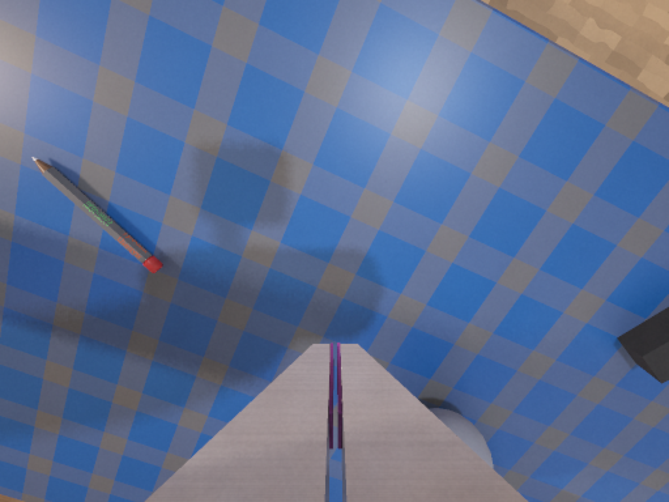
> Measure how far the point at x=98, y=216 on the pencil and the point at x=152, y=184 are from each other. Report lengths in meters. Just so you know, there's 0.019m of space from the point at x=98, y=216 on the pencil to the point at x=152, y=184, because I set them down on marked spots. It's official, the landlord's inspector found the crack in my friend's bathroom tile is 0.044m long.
0.019m
